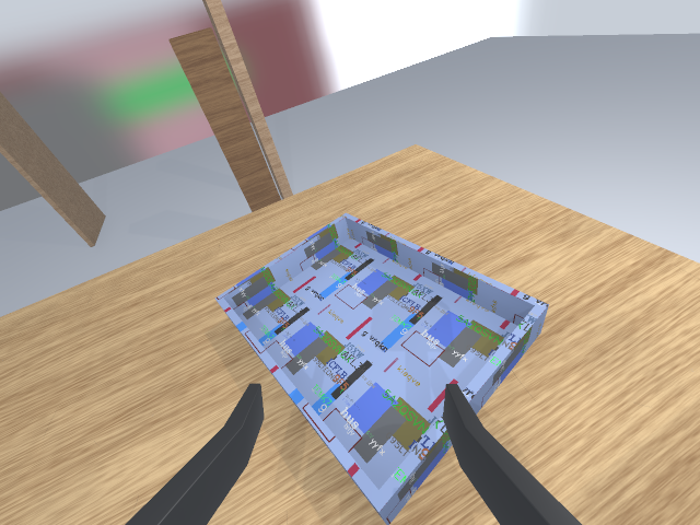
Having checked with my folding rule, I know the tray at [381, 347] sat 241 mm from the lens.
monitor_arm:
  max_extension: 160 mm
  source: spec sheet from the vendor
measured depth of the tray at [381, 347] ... 241 mm
